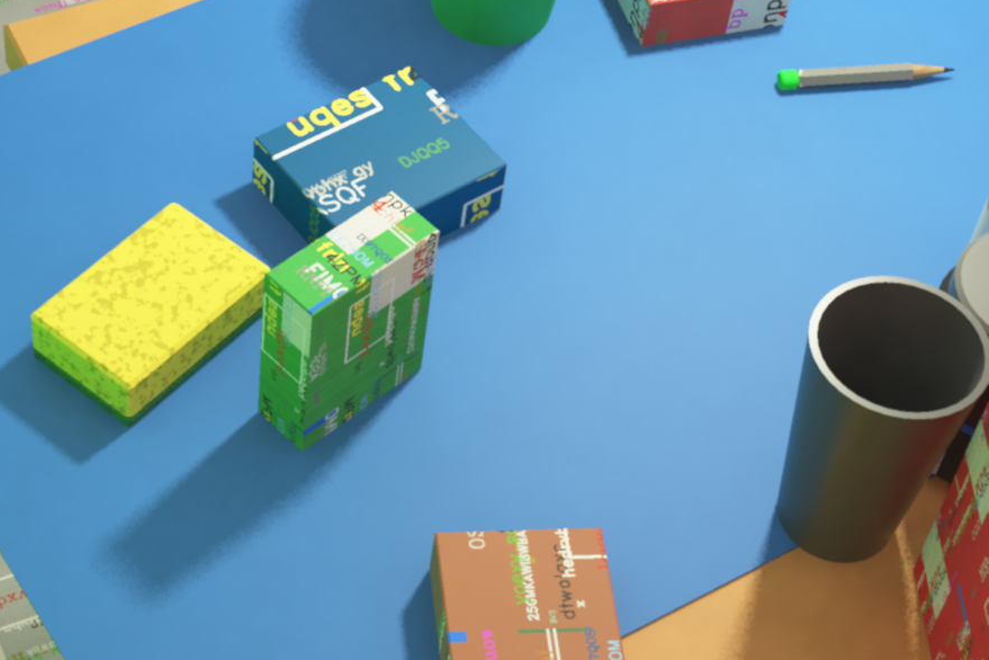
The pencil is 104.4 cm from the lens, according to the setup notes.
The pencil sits 104.4 cm from the camera.
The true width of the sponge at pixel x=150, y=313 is 5.9 cm.
